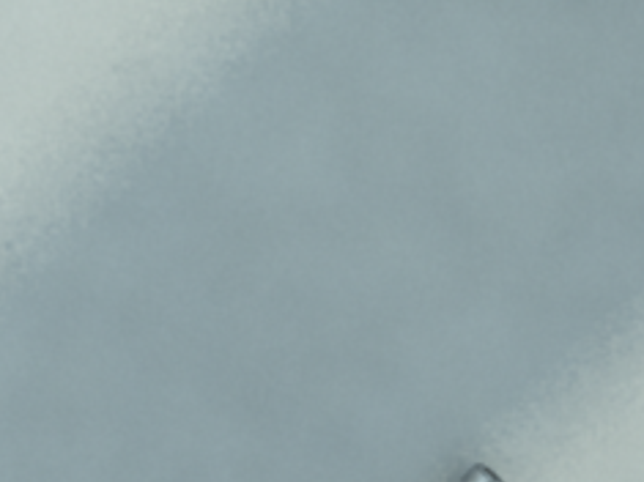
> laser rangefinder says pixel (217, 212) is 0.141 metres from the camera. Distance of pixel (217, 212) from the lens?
0.141 metres
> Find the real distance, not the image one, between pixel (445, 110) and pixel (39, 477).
0.077 metres
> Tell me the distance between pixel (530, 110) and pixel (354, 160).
0.025 metres
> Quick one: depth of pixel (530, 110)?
0.143 metres
